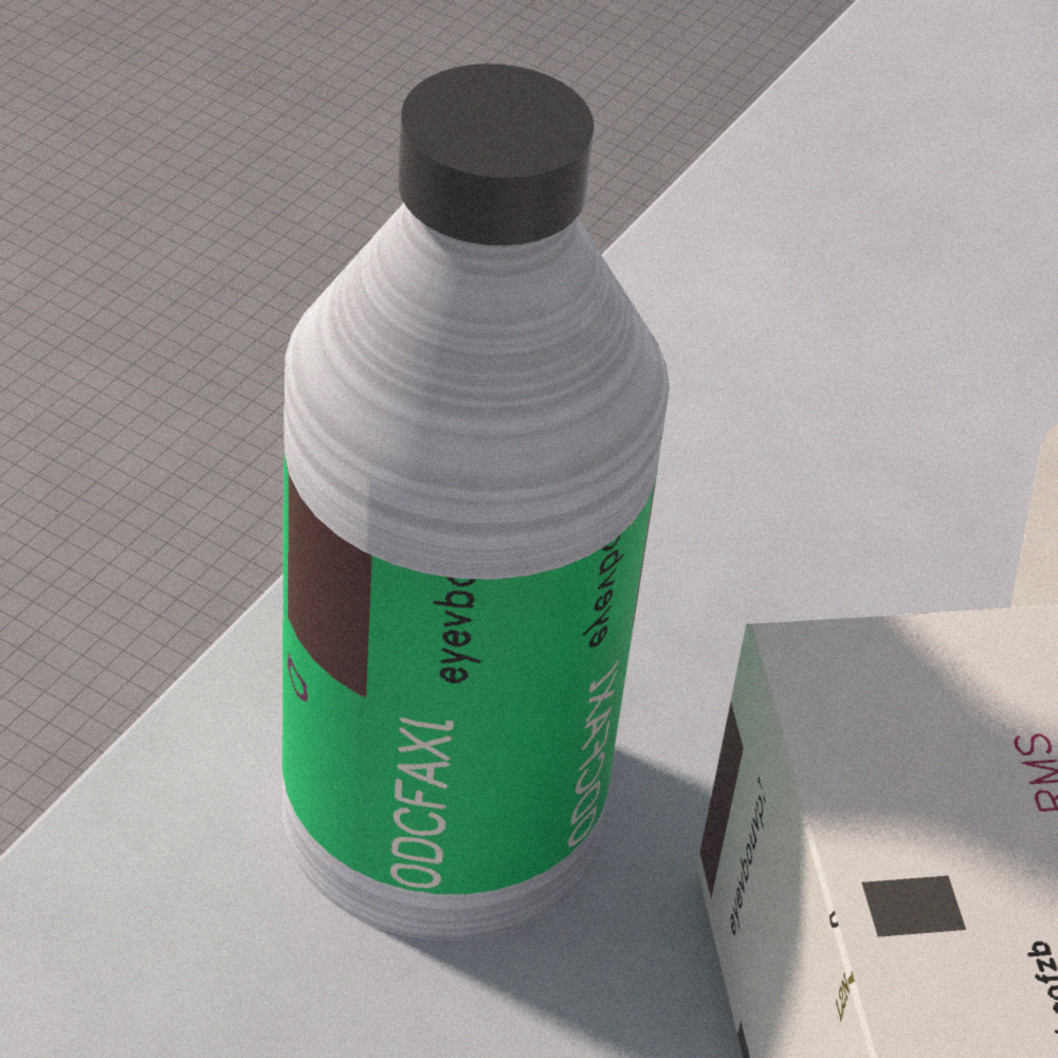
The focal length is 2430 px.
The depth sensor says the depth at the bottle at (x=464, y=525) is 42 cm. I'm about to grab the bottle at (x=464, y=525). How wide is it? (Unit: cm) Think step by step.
Depth ≈ 42.0 cm (from the question)
Edge pixels: (284, 499), (652, 504)
Apparent size = √((652 − 284)² + (504 − 499)²) = 368 px
Real size = depth × apparent size ÷ focal length = 42.0 × 368 ÷ 2430 = 6.4 cm
